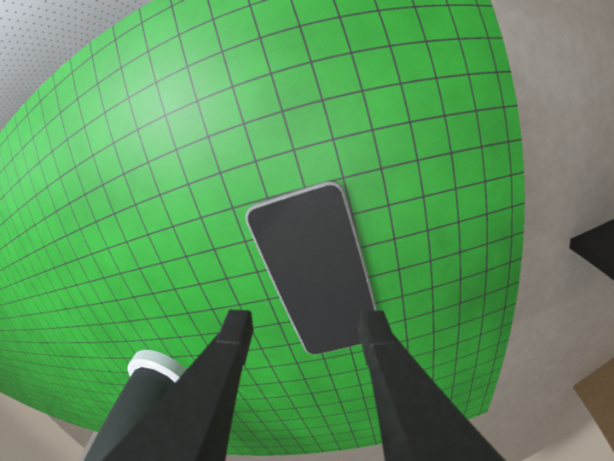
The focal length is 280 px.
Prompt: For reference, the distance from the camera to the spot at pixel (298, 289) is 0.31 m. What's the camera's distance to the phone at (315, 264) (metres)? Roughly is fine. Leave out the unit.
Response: 0.3

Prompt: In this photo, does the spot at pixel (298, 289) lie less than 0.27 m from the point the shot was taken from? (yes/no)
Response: No.

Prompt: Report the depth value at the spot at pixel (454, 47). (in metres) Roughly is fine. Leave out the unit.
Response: 0.22

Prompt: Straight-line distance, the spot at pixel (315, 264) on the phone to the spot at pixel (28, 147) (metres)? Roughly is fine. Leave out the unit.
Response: 0.45

